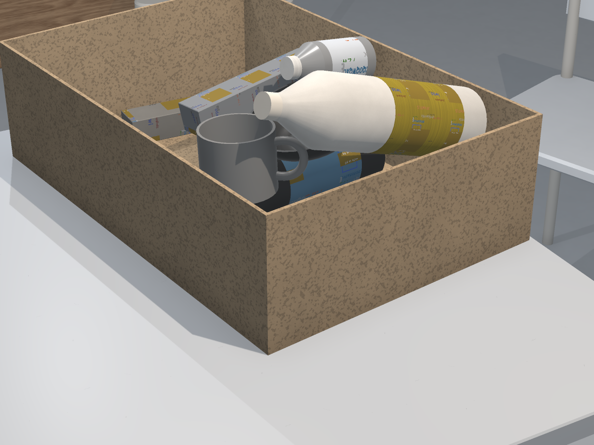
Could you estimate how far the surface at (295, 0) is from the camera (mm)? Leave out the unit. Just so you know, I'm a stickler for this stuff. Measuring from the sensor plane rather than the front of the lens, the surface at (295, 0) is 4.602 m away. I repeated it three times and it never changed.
4602

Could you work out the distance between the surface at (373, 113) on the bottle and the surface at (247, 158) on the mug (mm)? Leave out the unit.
142

